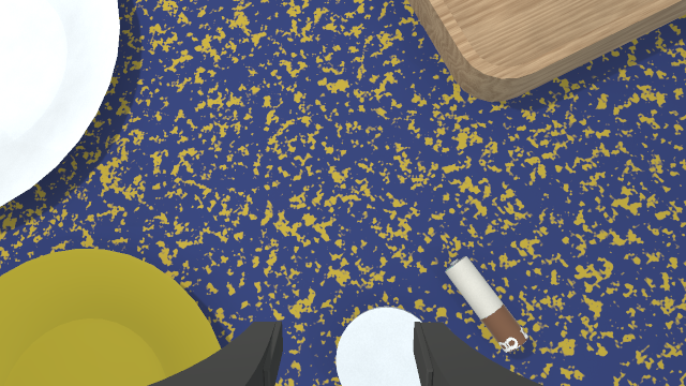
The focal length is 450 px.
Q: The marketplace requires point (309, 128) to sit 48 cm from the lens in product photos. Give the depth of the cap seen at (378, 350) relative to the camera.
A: 22.7 cm
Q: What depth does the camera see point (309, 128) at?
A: 27.3 cm
